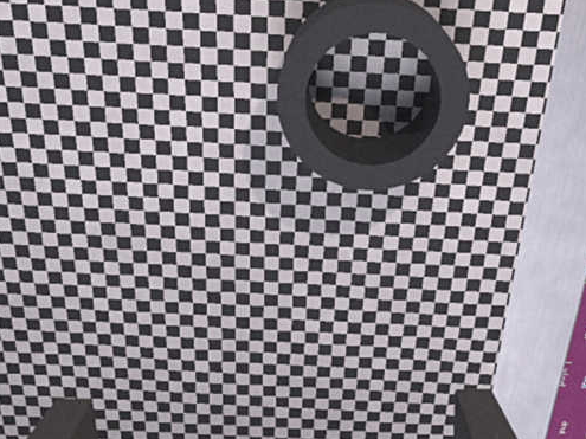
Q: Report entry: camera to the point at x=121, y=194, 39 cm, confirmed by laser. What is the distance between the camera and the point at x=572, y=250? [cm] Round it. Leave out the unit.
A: 39
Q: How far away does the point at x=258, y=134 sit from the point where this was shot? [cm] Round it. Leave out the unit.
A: 37
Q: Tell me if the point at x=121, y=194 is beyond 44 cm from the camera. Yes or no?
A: no
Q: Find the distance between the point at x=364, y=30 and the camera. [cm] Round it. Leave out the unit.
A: 30
